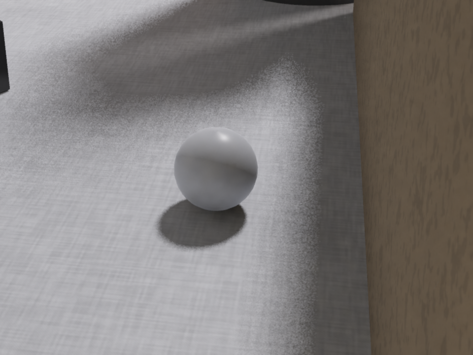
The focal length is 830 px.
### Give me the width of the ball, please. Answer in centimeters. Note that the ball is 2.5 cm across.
2.5

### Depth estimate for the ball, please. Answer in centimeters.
24.3

